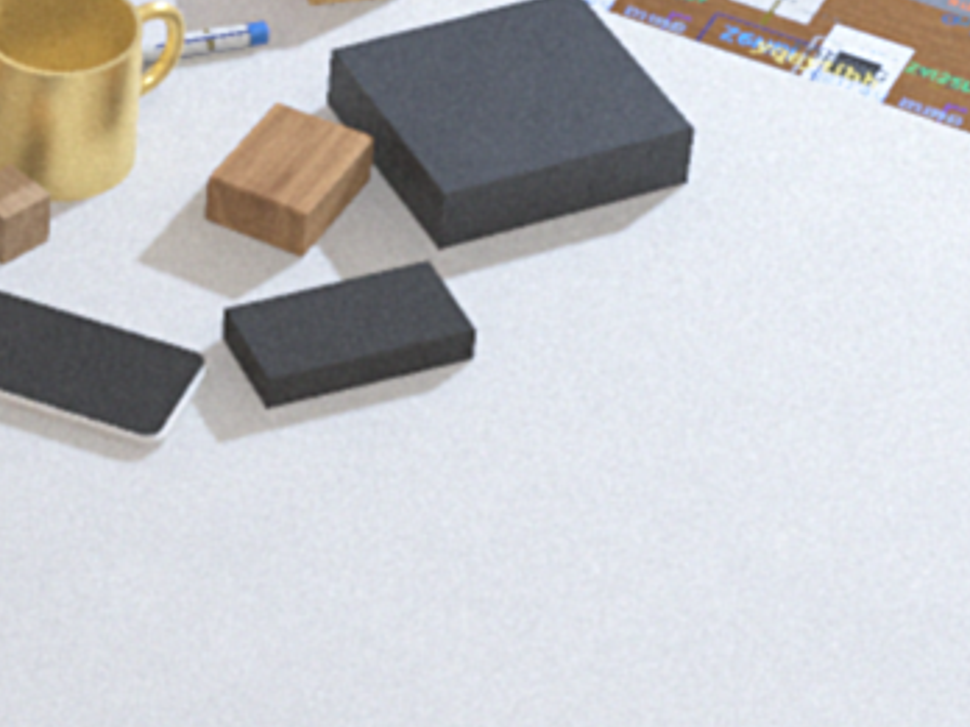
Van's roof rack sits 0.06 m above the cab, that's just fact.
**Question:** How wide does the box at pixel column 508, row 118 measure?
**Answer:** 0.15 m.

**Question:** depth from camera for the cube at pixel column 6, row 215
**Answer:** 2.49 m.

